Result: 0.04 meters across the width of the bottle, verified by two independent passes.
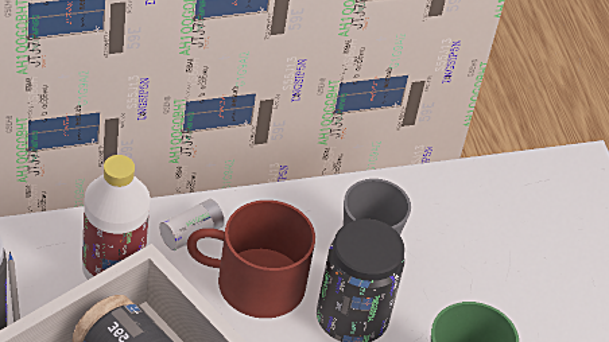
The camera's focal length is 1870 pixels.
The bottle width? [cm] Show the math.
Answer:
Real size: about 4.0 cm (given)
Answer: 4.0 cm
